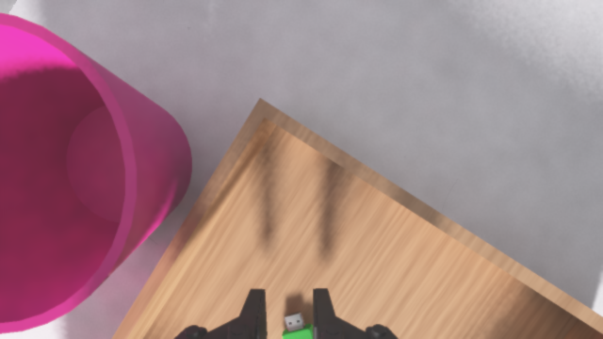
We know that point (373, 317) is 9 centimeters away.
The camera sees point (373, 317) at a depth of 9 centimeters.
